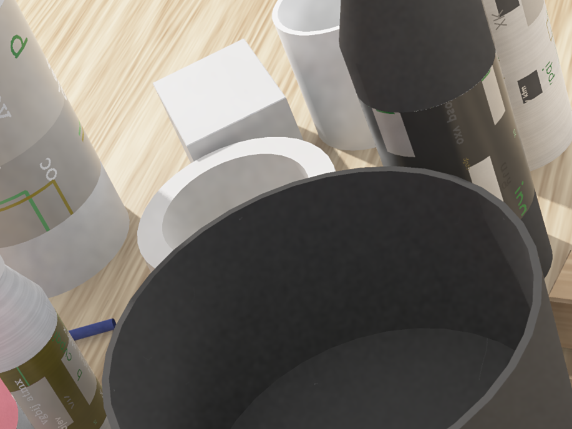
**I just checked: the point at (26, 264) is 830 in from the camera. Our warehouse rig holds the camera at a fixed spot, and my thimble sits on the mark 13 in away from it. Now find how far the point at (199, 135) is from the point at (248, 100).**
1.3 in

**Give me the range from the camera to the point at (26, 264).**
I think there's been a mix-up: it looks like 27.8 in, not 830 in.

